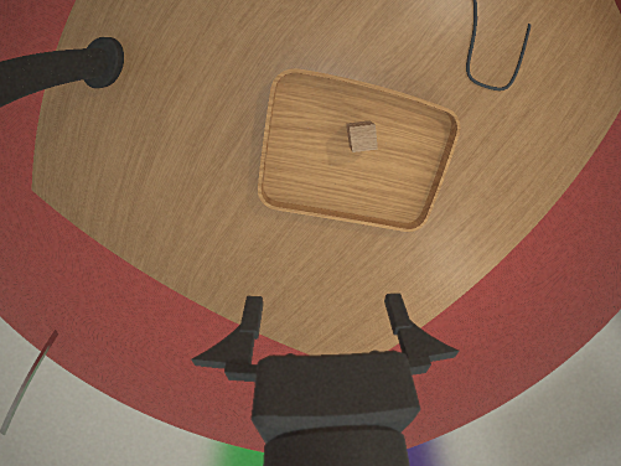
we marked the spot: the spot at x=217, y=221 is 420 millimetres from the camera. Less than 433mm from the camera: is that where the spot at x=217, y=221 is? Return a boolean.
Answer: True
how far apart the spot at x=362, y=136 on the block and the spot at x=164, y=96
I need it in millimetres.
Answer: 281mm
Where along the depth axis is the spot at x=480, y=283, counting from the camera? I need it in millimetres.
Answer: 1267mm
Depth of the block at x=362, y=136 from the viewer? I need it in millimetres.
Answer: 317mm
